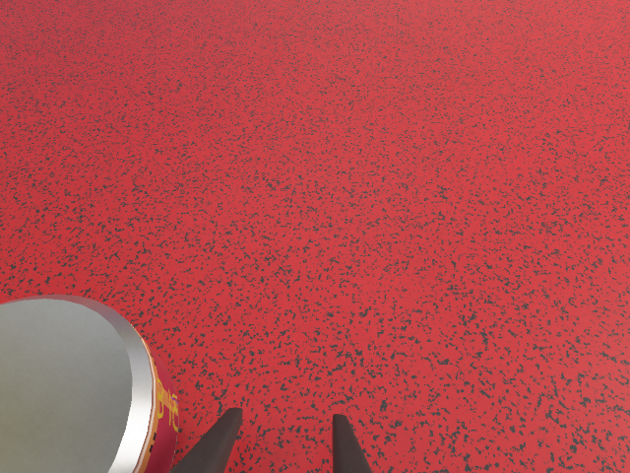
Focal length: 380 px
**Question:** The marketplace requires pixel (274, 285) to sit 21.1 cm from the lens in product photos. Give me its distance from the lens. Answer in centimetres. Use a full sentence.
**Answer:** The z-distance from the camera to pixel (274, 285) is 16.6 cm.

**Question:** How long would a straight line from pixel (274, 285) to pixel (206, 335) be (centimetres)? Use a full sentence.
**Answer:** Pixel (274, 285) and pixel (206, 335) are 3.5 cm apart.

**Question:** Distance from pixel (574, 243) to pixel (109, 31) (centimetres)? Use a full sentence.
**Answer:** As the crow flies, pixel (109, 31) to pixel (574, 243) is 38 cm.

